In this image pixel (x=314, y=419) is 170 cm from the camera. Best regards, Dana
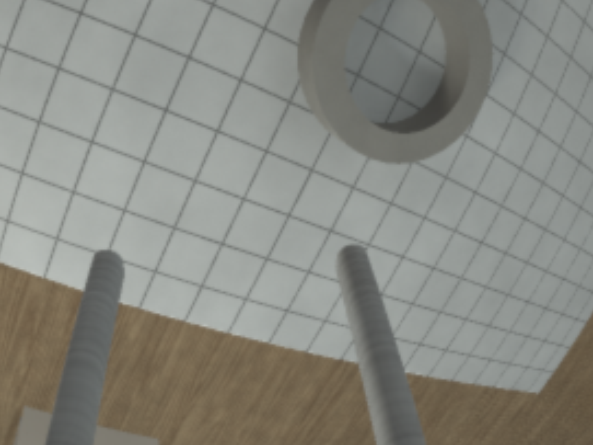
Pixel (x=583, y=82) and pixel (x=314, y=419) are 158.6 cm apart.
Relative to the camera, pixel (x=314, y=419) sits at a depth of 170 cm.
